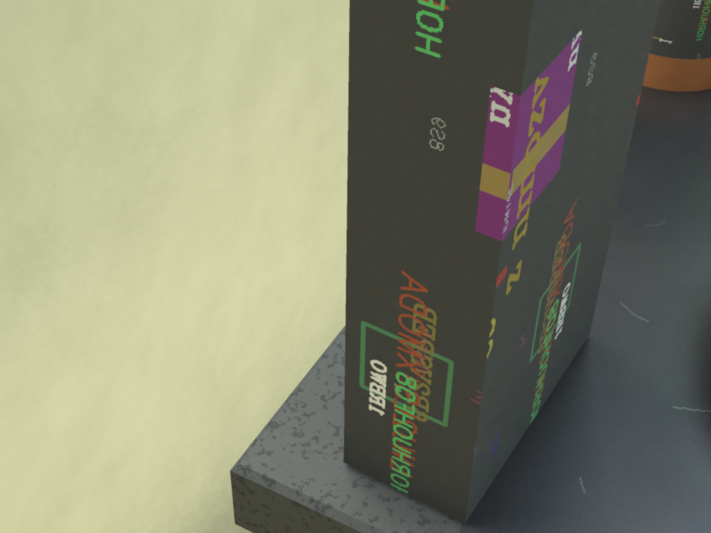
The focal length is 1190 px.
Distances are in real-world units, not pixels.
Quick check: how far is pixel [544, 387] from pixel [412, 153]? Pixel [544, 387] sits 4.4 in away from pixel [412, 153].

4.4 in

